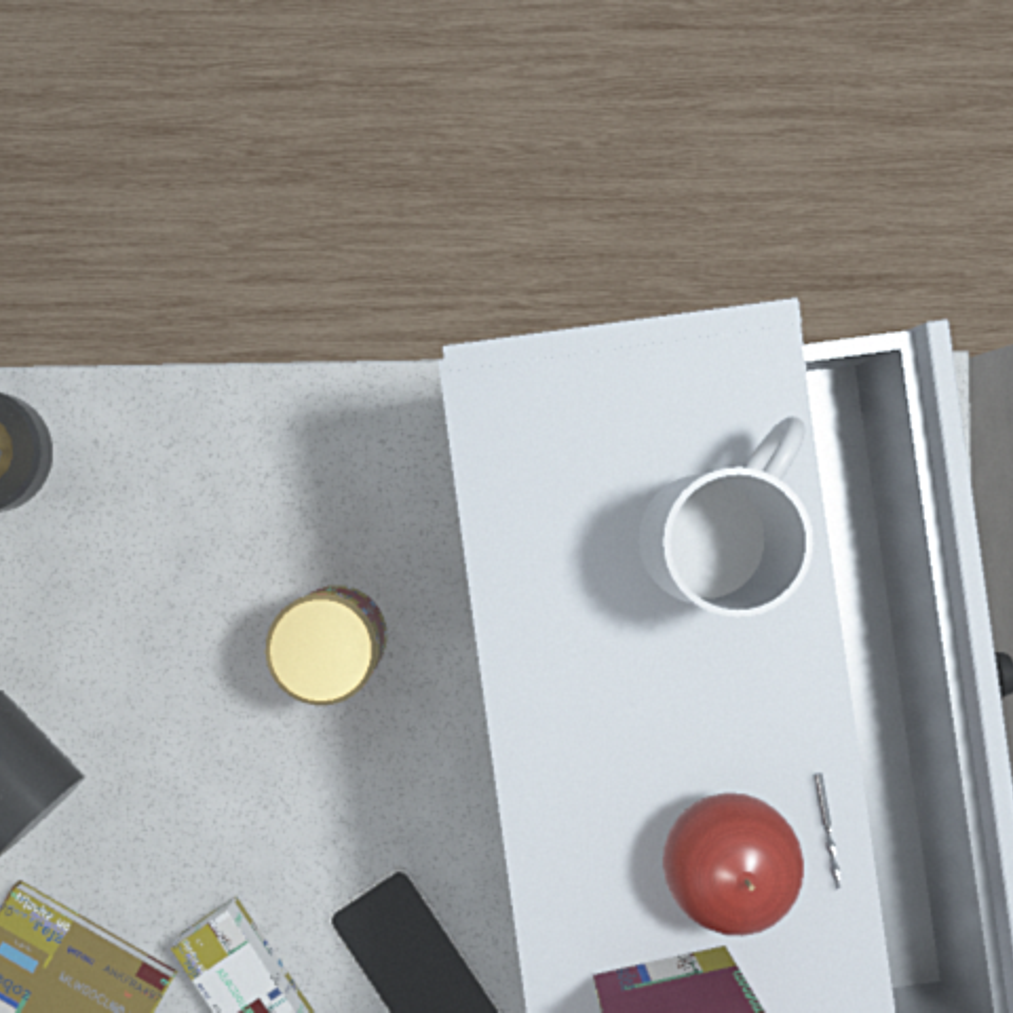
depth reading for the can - 0.83 m
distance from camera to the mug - 0.67 m
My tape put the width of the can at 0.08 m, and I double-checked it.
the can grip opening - 0.08 m
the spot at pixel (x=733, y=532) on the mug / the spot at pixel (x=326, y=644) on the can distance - 0.3 m
